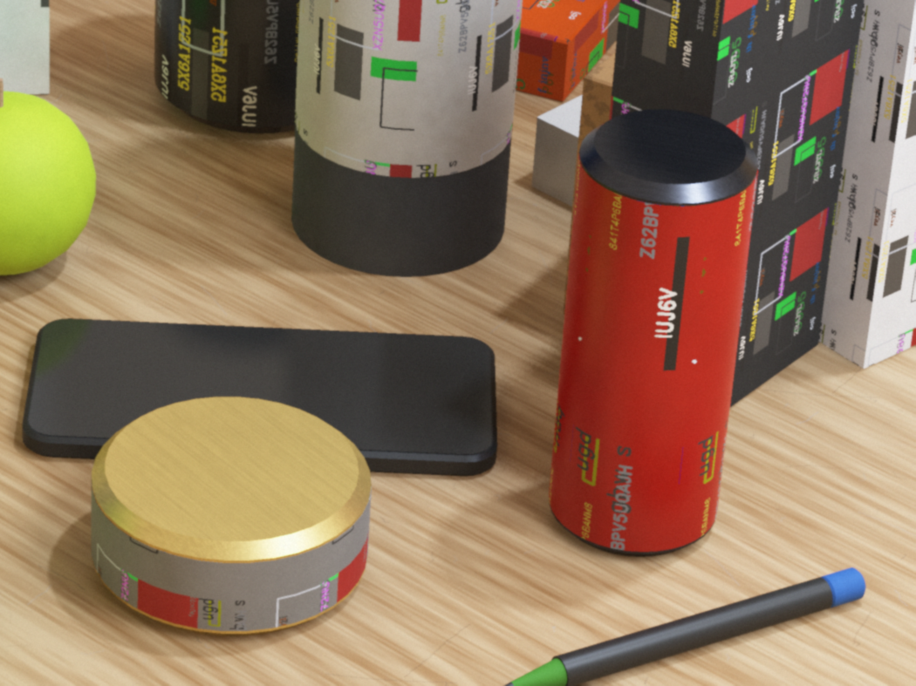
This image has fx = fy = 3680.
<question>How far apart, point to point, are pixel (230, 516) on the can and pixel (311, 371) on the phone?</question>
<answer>About 0.126 m</answer>
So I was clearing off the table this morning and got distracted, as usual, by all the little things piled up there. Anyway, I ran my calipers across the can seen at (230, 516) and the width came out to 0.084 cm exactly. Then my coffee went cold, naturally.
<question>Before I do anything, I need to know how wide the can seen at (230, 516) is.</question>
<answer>Roughly 0.084 m. The 0.084 cm figure must have the wrong number or unit.</answer>
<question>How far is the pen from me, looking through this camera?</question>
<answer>About 1.097 m</answer>
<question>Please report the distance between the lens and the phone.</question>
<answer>About 1.209 m</answer>
